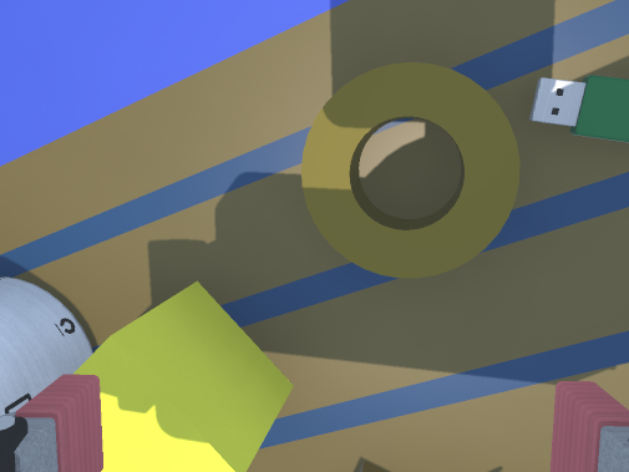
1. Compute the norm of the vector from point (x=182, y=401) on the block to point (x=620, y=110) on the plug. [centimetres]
approximately 14.4 cm
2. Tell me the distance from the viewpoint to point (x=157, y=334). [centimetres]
approximately 15.1 cm
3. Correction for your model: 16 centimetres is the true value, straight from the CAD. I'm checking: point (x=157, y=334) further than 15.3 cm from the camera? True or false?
true
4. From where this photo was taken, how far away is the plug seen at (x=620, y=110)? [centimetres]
approximately 14.6 cm
